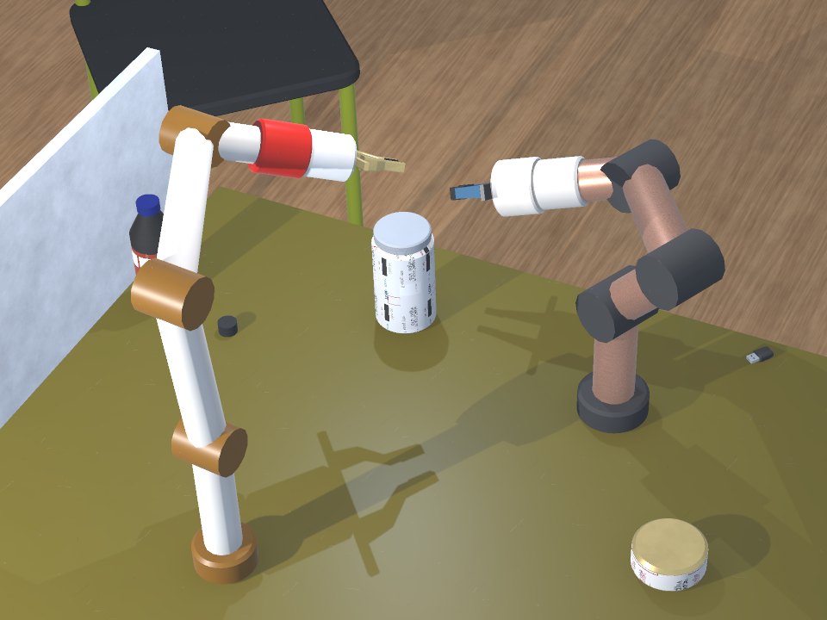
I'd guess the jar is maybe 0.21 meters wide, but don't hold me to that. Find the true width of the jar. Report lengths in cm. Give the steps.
Depth ≈ 243.0 cm
Edge pixels: (373, 274), (434, 271)
Span in pixels = √((434 − 373)² + (274 − 271)²) = 61 px
Focal length ≈ 1930 px
Real span = depth × span in pixels / focal length = 243.0 × 61 / 1930 = 7.7 cm
